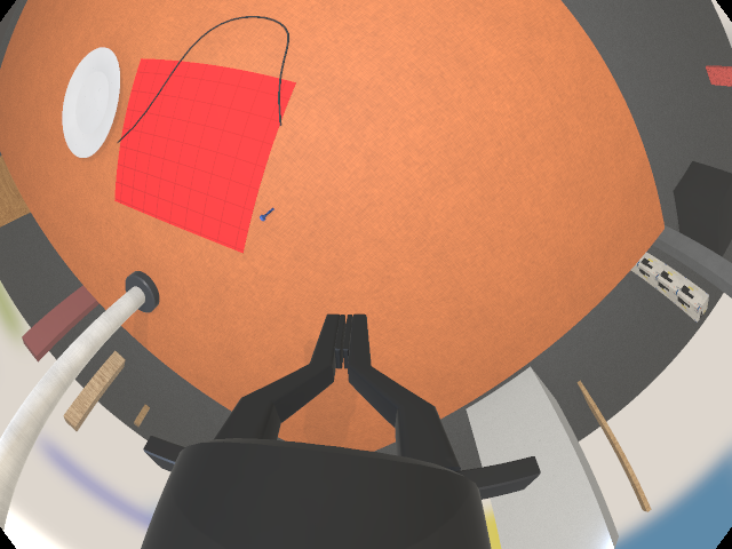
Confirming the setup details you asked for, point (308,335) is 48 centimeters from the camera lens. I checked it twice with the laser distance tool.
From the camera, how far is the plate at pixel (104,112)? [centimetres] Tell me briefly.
27.8 cm from the camera.

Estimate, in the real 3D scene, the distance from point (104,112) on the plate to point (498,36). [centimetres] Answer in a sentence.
I get 66.4 cm.

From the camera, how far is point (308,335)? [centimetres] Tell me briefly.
Depth: 48 cm.

